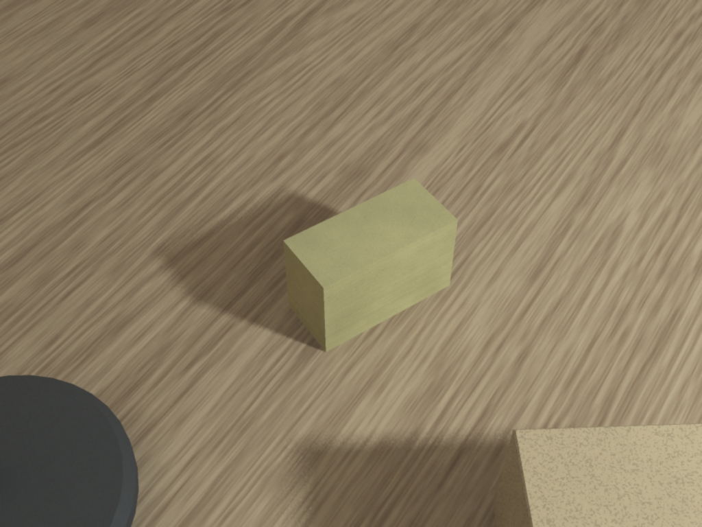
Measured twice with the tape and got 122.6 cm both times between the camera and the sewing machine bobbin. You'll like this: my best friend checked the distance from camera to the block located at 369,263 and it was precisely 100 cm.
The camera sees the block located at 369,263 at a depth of 100 cm.
